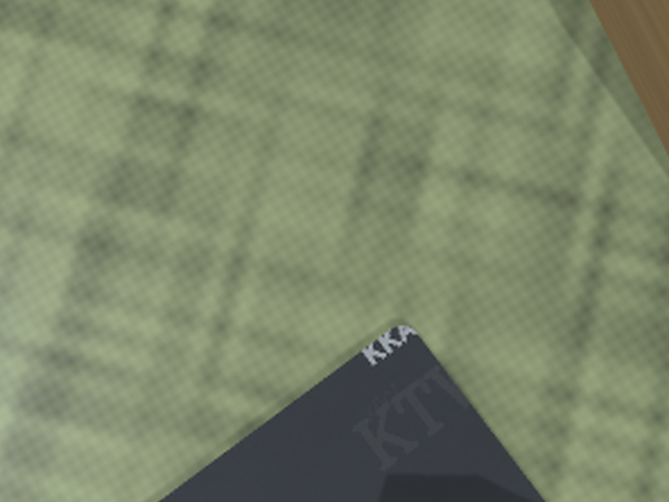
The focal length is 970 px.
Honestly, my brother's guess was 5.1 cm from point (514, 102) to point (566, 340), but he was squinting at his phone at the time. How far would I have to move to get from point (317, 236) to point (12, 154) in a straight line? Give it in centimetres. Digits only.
5.6

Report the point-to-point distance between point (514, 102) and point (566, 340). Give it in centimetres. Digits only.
4.2

